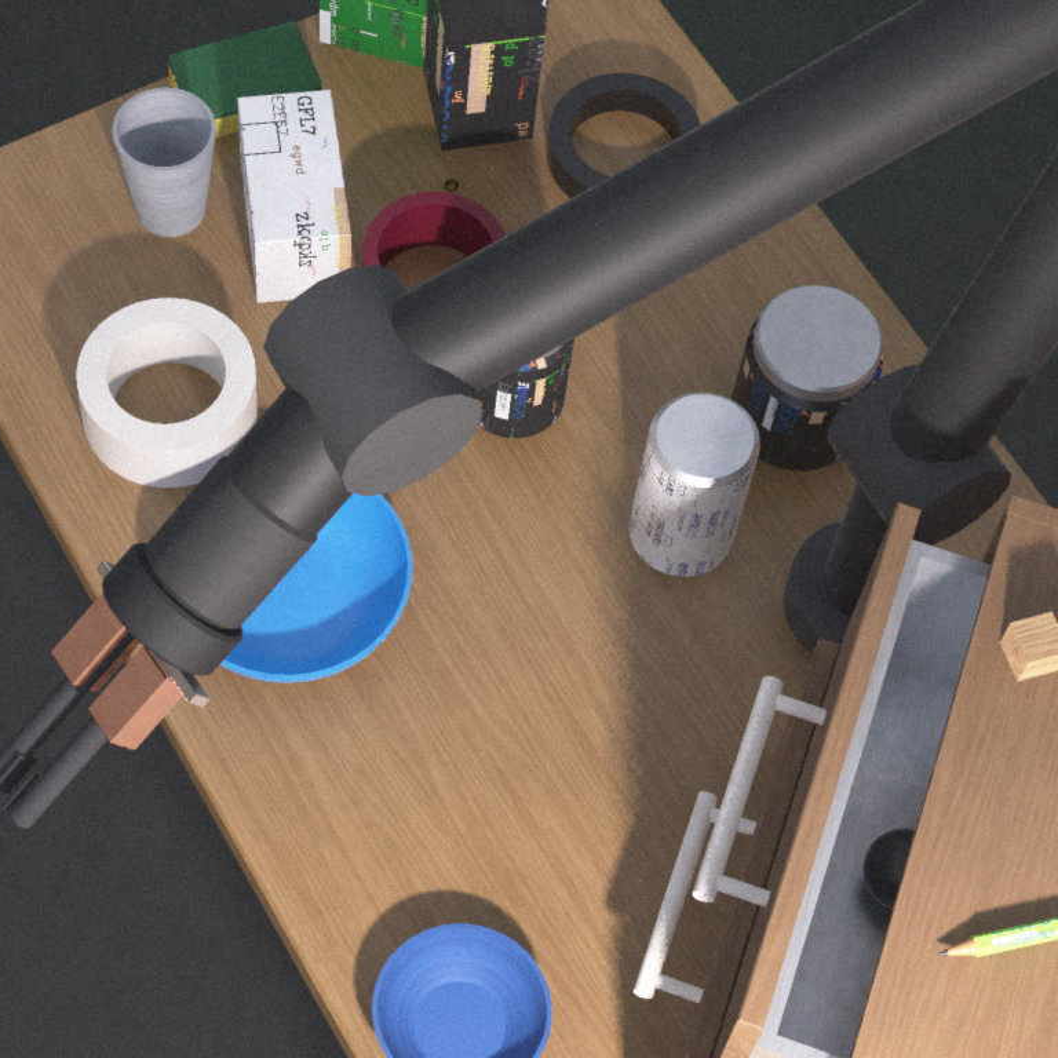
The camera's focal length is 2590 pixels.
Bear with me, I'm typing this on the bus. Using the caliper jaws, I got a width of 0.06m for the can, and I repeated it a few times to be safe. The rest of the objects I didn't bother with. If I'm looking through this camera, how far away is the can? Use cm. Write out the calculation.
Physical size = 6.0 cm, as given
Edges: (640, 471), (744, 497)
Apparent size = sqrt((744 - 640)^2 + (497 - 471)^2) = 107 px
Distance from the camera = focal length * physical size / apparent size = 2590 * 6.0 / 107 = 145.2 cm
